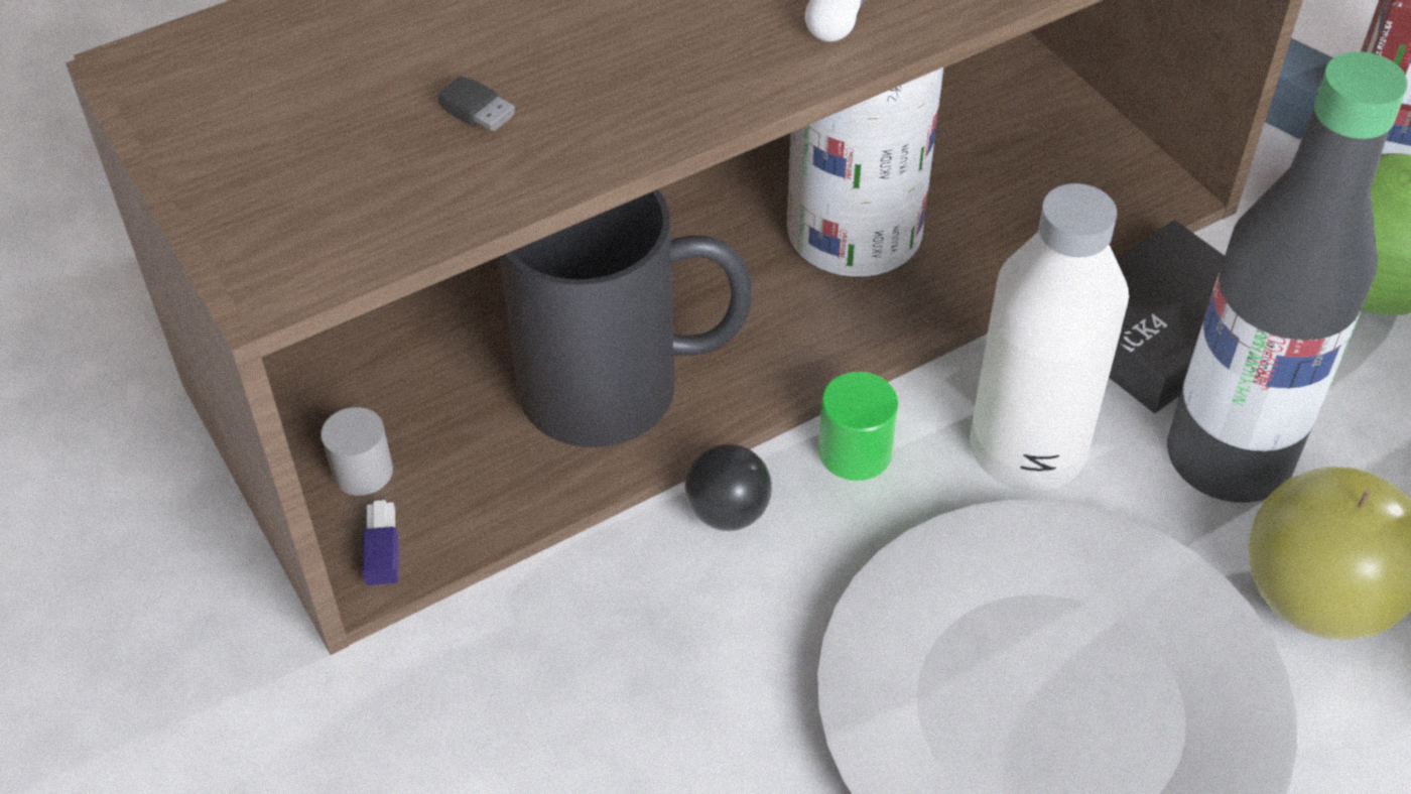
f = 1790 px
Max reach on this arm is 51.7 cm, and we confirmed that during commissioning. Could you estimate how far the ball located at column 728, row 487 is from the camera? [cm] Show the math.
Physical size ≈ 3.8 cm
Edge pixels: (685, 487), (771, 487)
Size in pixels = 771 − 685 = 86 px
Distance from the camera = focal length × physical size / size in pixels = 1790 × 3.8 / 86 = 79.1 cm
